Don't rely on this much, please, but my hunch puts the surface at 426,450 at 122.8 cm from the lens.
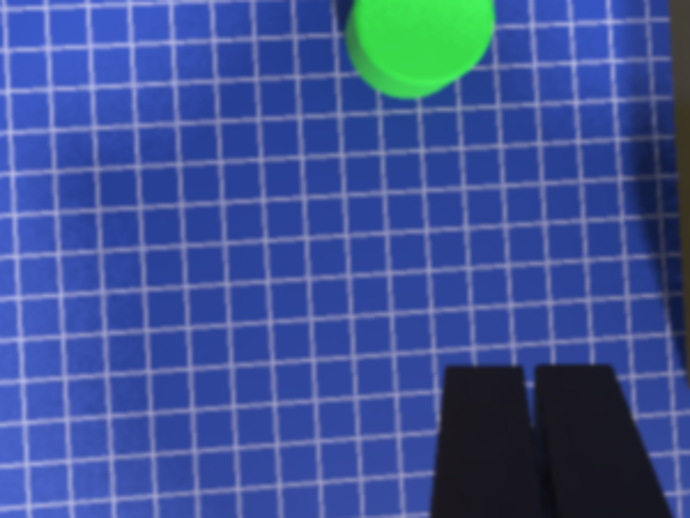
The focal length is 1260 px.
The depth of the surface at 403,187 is 31.1 cm.
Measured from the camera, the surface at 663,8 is 31.1 cm away.
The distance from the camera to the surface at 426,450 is 31.4 cm.
